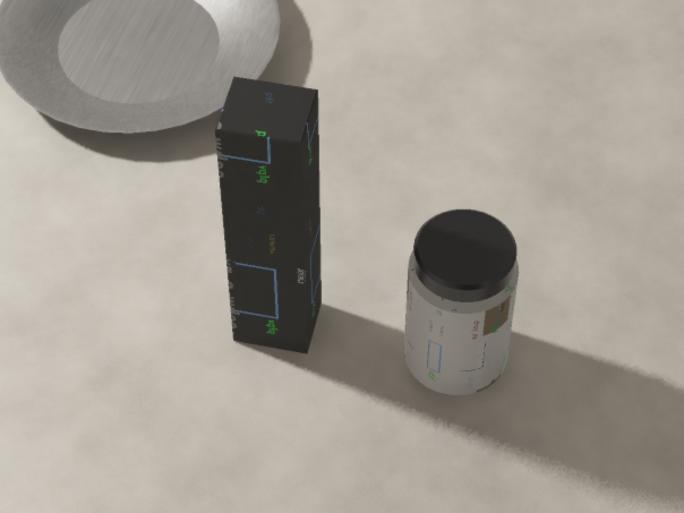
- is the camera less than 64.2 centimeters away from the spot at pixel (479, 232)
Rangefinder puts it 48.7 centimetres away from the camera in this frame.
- Yep
